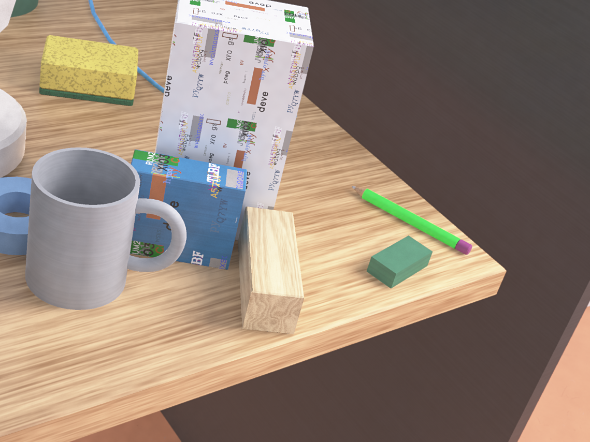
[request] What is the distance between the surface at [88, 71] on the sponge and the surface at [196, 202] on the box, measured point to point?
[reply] Around 242 mm
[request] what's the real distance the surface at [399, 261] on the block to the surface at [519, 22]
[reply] Around 294 mm
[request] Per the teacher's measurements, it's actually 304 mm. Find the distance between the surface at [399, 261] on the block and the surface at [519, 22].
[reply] 304 mm
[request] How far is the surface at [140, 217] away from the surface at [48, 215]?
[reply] Around 97 mm
